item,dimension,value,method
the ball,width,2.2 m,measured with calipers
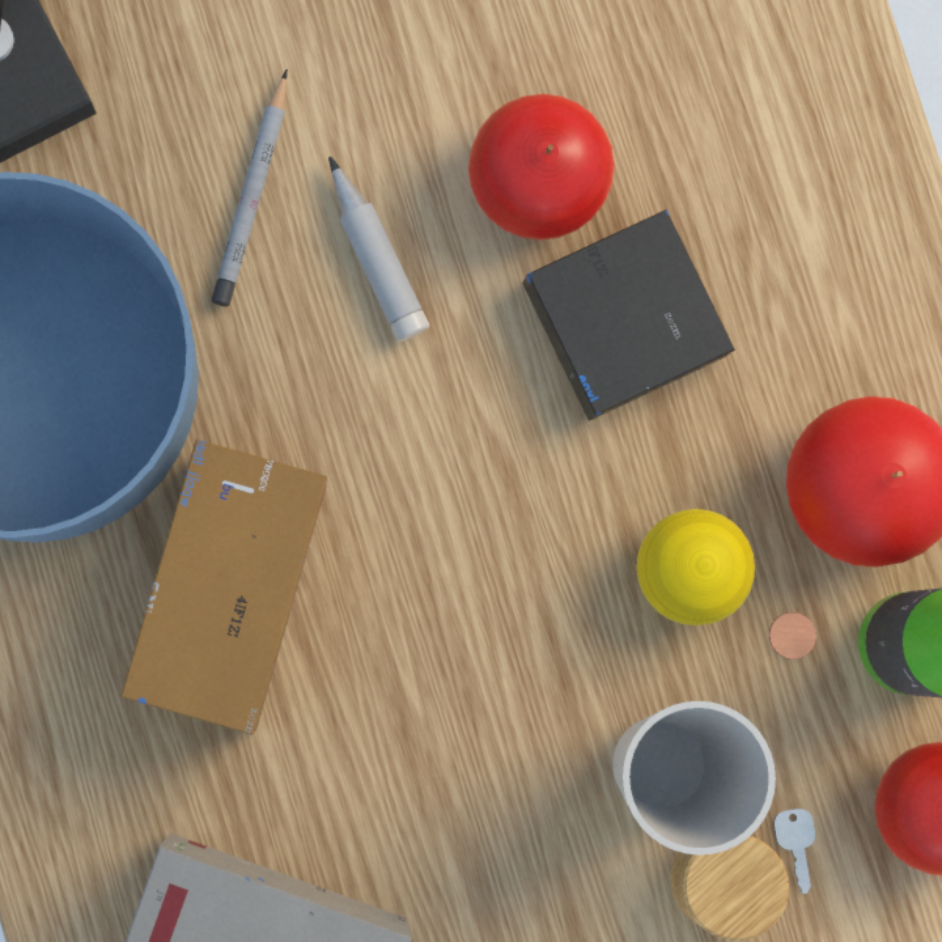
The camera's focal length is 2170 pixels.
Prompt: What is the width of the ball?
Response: That 2.2 m doesn't fit this picture. I'd estimate 2.2 in.

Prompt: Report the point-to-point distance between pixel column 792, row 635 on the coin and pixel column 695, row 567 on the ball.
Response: That's roughly 3.4 in.

